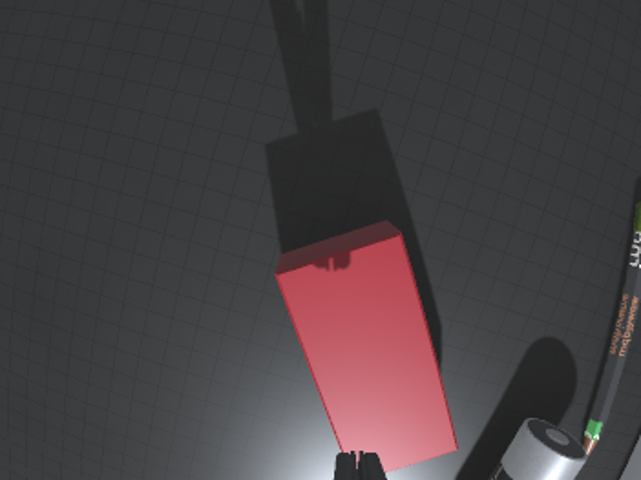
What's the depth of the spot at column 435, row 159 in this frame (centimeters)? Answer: Its depth is about 17 cm.
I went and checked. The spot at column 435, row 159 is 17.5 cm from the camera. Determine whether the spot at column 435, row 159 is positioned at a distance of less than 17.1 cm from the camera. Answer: no
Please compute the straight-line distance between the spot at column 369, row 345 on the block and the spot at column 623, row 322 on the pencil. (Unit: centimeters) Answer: 12 cm
